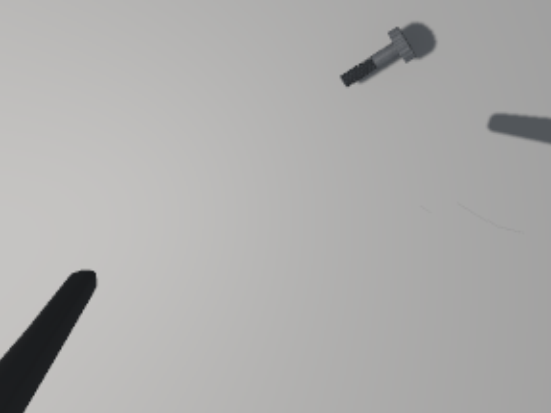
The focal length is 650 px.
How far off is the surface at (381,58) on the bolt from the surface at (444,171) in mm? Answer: ~45 millimeters
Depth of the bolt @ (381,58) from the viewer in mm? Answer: ~210 millimeters
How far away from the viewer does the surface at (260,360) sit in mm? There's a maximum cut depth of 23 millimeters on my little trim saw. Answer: ~252 millimeters
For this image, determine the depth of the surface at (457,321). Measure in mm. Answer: ~227 millimeters
